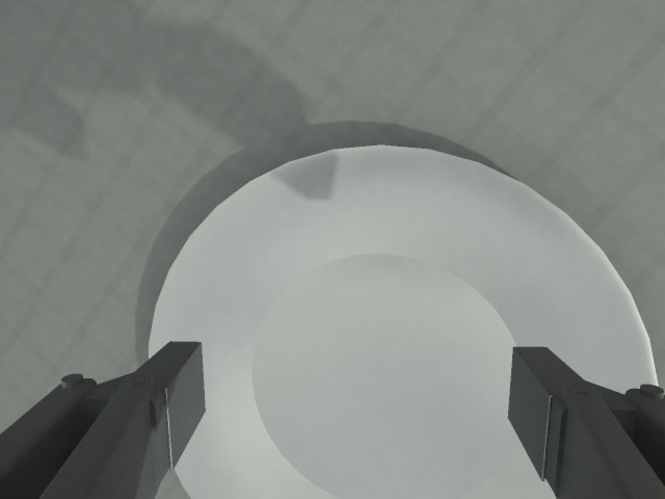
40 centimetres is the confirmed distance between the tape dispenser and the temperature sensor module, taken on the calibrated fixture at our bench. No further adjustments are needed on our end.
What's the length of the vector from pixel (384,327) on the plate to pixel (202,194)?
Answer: 11.9 centimetres
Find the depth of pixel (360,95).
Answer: 25.2 centimetres
